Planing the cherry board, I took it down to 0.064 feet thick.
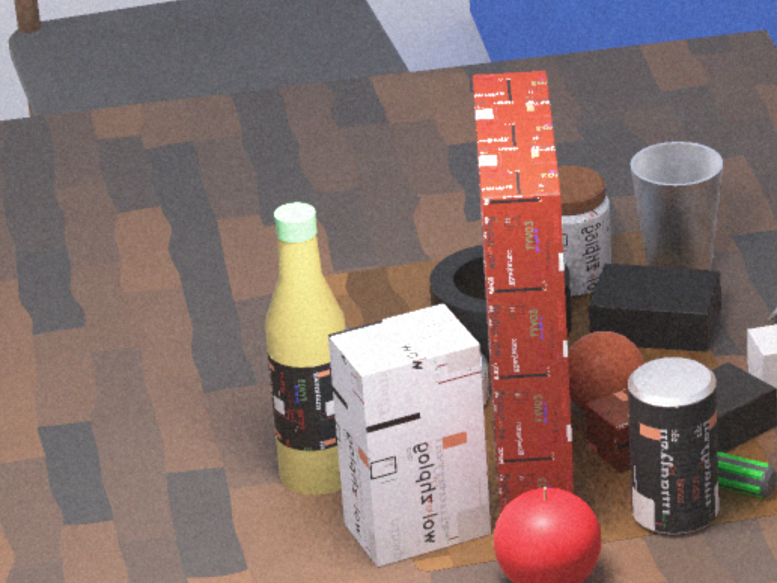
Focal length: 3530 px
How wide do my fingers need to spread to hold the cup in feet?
0.2

